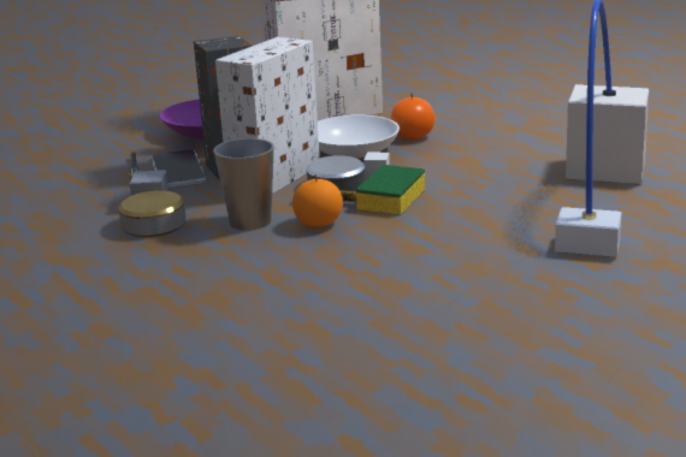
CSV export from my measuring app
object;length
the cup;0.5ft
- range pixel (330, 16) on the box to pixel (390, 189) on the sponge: 1.7ft
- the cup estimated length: 0.5ft
